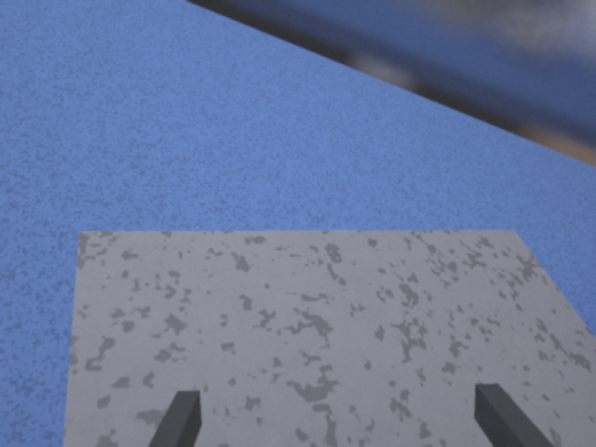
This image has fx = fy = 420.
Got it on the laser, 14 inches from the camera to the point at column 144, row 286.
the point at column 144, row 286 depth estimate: 14 inches
